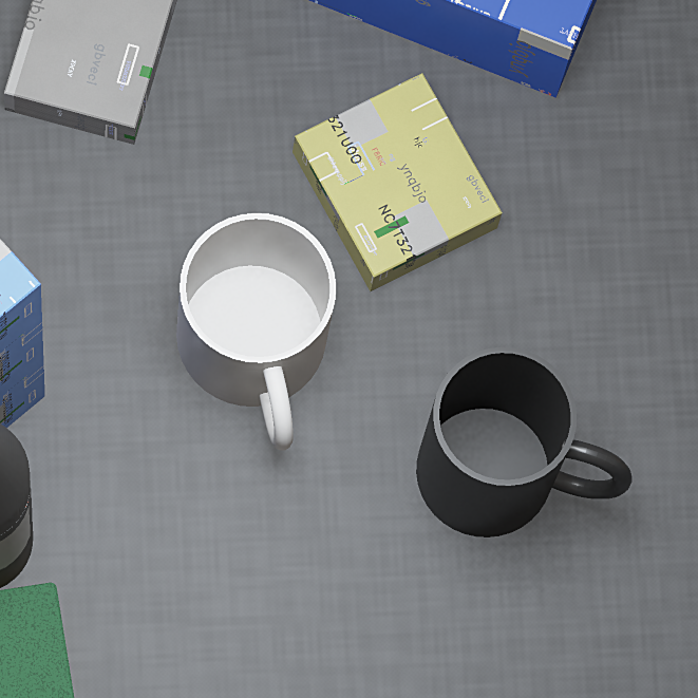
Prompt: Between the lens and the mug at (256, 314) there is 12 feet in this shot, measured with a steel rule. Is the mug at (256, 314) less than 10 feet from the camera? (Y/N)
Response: N.

